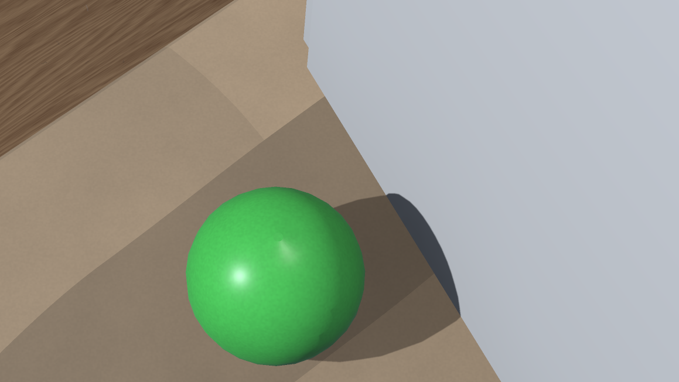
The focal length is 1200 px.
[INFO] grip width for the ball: 4 cm
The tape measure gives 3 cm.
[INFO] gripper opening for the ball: 3 cm
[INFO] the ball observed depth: 19 cm
